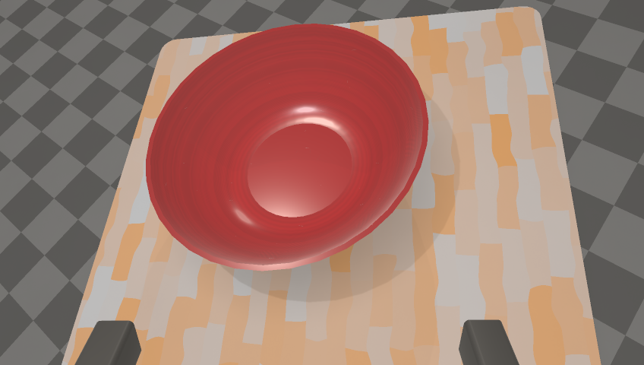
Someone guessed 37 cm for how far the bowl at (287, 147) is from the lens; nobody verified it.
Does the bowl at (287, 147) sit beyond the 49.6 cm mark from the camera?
no
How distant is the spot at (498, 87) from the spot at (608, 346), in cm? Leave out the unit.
17
